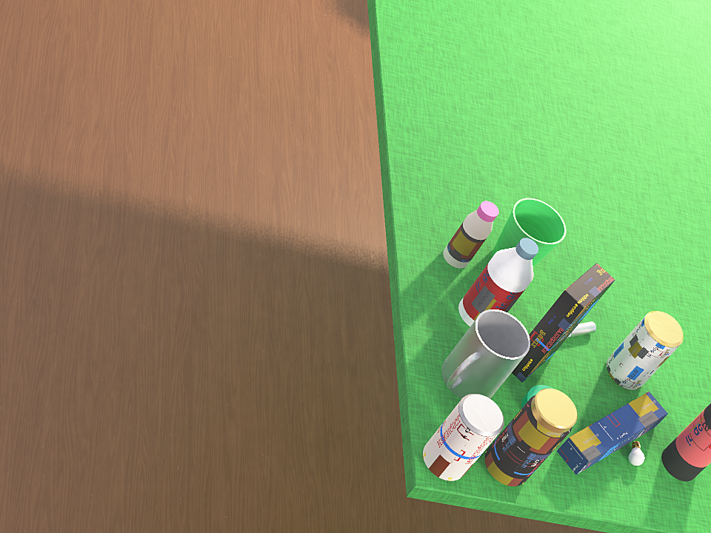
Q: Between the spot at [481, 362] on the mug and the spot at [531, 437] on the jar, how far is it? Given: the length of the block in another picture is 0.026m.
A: 0.14m
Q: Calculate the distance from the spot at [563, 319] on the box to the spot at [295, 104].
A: 1.56m
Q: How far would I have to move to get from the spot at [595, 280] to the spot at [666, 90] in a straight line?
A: 0.83m
